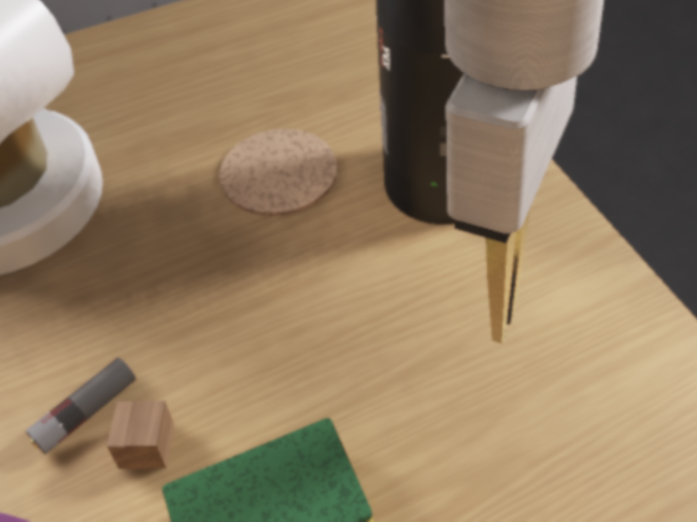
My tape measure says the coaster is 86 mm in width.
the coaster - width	86 mm.
